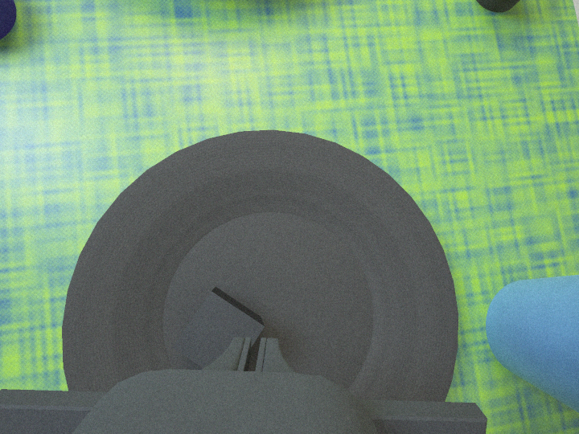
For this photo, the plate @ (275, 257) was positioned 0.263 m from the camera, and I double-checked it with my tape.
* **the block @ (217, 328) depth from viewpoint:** 0.215 m
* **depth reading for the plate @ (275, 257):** 0.263 m
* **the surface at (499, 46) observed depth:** 0.316 m
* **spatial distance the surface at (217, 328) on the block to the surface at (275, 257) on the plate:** 0.069 m
